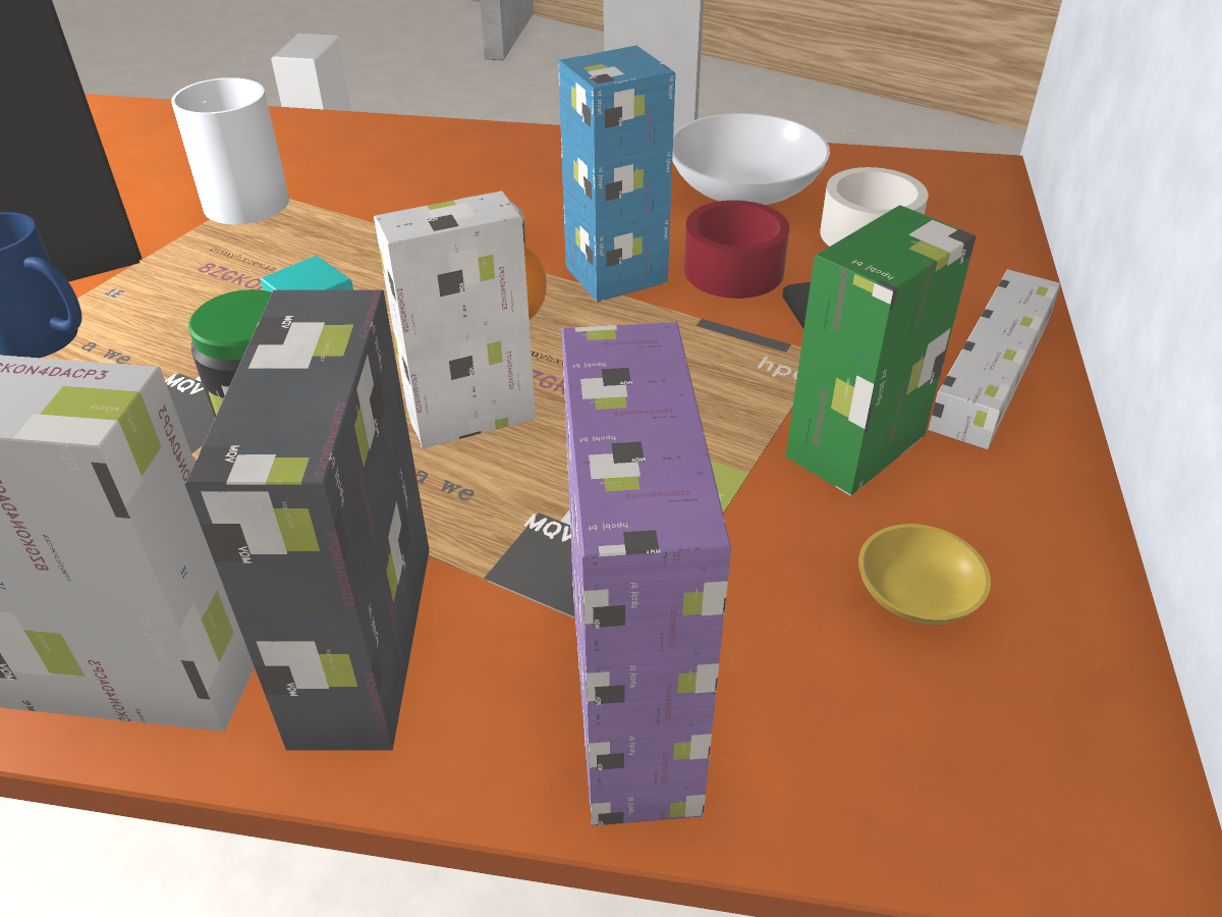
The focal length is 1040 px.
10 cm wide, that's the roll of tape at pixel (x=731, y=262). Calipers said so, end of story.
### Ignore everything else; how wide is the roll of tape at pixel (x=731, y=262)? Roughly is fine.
10 cm

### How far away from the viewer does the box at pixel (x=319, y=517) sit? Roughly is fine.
52 cm

